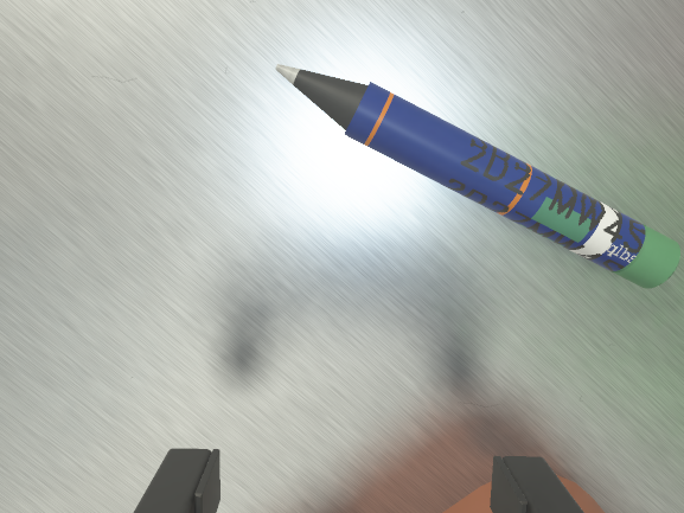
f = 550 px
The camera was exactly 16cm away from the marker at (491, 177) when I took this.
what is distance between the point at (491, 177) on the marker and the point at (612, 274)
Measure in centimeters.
about 6cm

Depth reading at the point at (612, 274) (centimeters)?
about 18.4cm

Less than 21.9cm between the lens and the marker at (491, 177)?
yep

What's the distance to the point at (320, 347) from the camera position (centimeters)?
about 18.9cm

